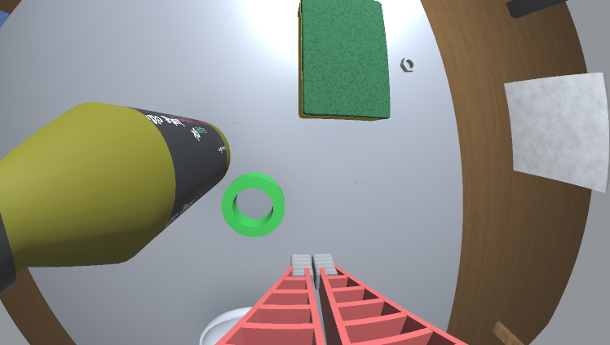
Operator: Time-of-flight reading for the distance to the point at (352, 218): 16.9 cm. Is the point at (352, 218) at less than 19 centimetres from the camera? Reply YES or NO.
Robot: YES
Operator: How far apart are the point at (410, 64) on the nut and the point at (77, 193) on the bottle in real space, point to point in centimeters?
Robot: 20.1
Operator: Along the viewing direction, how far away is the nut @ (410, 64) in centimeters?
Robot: 15.4
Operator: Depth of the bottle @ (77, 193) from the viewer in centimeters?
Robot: 2.8
